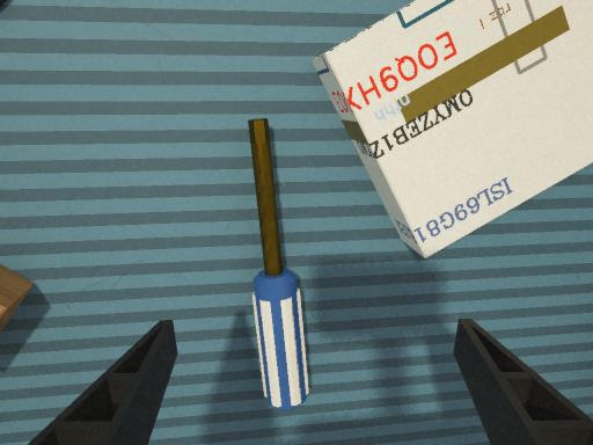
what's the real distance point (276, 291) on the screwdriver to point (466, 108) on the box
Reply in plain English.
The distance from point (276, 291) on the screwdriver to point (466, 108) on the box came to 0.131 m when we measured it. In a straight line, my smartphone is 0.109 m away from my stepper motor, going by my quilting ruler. I get 0.131 m.
